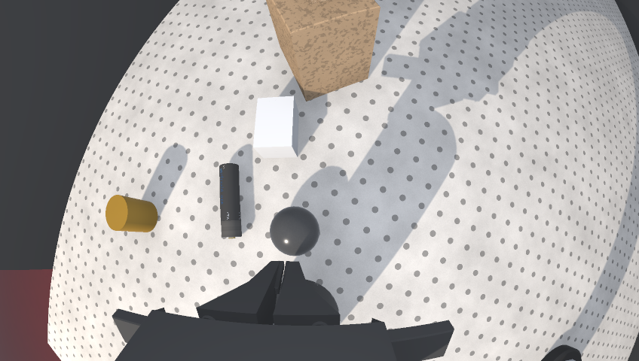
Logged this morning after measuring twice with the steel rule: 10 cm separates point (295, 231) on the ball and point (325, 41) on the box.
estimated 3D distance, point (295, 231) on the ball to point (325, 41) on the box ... 10 cm
